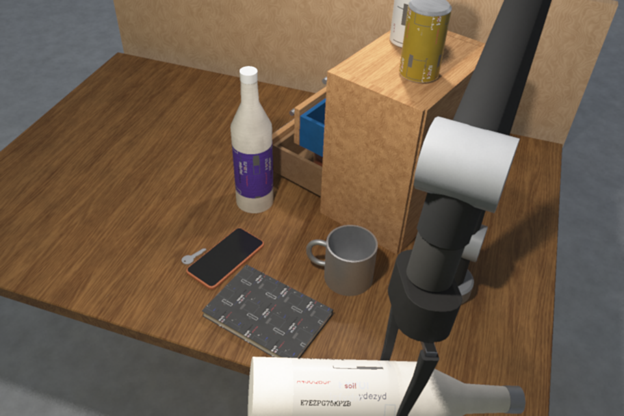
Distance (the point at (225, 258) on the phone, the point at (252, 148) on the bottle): 0.208 meters
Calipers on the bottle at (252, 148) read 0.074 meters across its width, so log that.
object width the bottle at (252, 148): 0.074 meters
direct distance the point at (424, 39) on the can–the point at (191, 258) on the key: 0.562 meters
